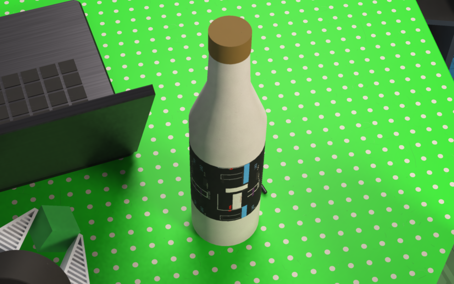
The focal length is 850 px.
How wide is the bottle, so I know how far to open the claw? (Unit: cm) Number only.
5.8
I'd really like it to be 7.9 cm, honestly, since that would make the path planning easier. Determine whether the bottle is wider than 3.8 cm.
Yes.
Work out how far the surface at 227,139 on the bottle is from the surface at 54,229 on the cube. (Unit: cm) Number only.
14.3
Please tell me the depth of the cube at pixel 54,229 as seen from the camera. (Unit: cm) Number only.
62.1
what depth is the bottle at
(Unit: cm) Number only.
62.5
